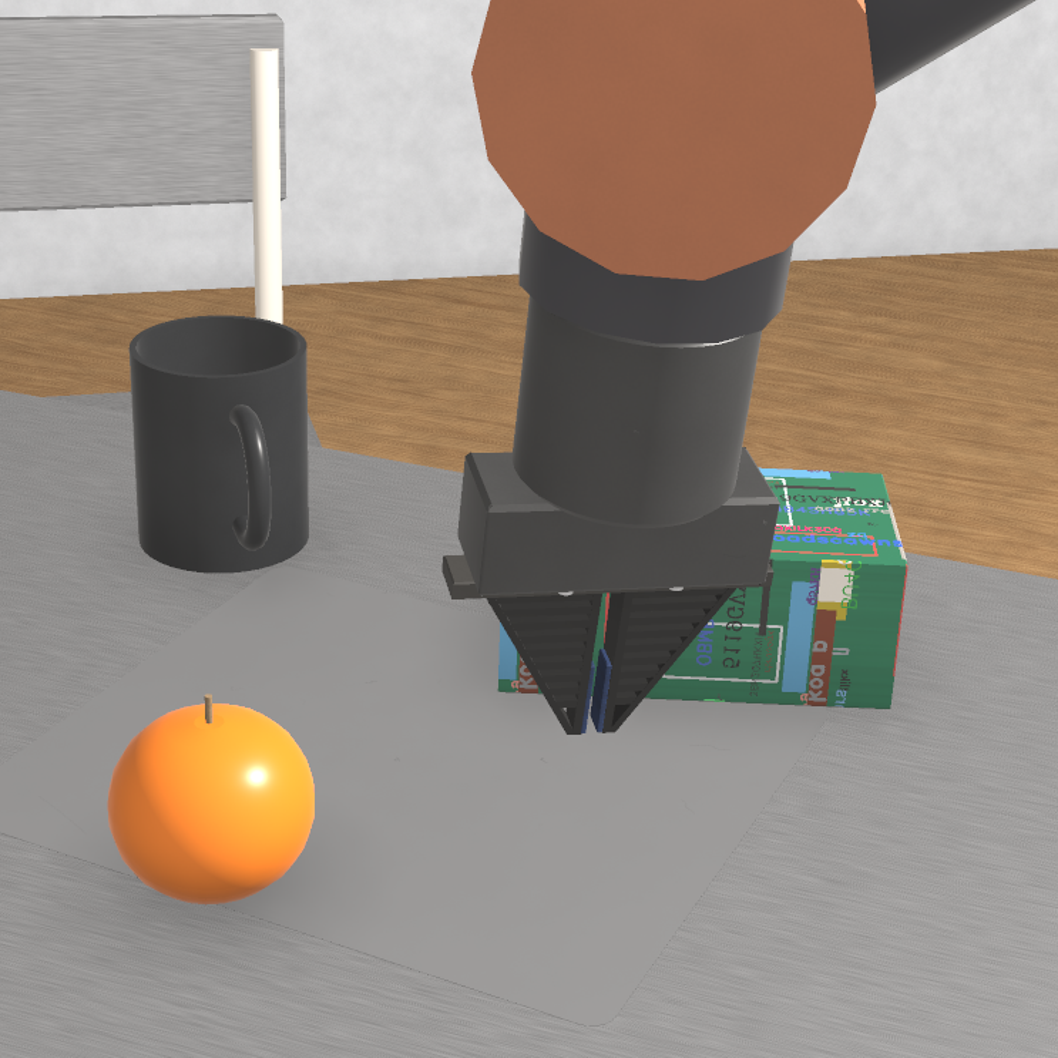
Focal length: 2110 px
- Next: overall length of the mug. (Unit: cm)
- 12.2 cm
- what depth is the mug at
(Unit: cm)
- 92.1 cm
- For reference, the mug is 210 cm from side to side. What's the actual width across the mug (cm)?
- 210 cm can't be right. It looks like about 7.6 cm.
